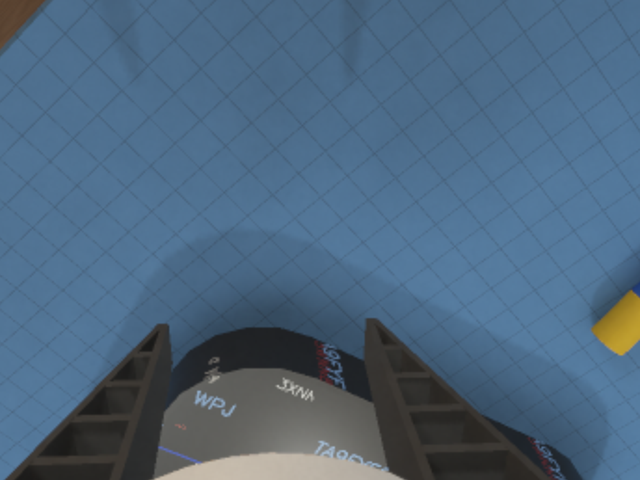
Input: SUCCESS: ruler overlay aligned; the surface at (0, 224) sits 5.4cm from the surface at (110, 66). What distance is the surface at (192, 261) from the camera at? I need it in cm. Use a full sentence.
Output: Seen from the camera, the surface at (192, 261) lies at a depth of 15.9cm.
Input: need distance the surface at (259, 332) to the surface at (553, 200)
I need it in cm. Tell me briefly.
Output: Straight-line distance, the surface at (259, 332) to the surface at (553, 200): 8.9cm.
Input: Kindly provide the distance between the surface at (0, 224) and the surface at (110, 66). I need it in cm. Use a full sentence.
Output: As the crow flies, the surface at (0, 224) to the surface at (110, 66) is 5.4cm.
